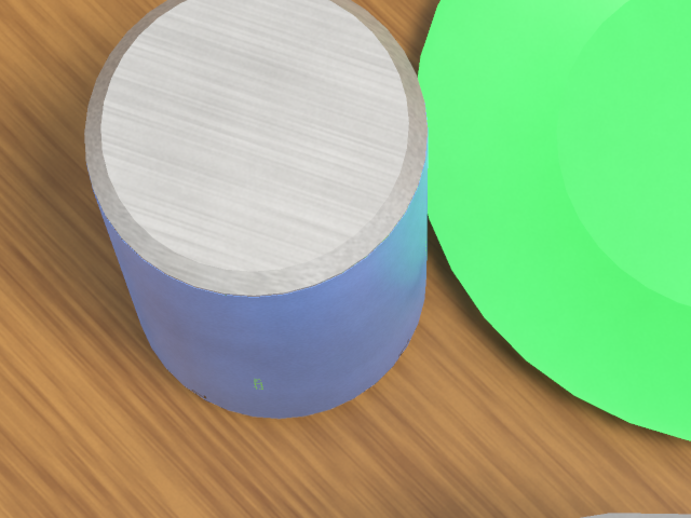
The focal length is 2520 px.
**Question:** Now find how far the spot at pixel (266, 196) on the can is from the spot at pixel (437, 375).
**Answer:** 4.6 inches

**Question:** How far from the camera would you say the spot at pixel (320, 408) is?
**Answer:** 24.6 inches

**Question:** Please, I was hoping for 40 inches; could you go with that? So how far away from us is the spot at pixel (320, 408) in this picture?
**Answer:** 24.6 inches

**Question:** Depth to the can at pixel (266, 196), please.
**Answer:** 21 inches

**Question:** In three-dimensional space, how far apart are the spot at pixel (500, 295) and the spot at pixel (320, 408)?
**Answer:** 2.1 inches

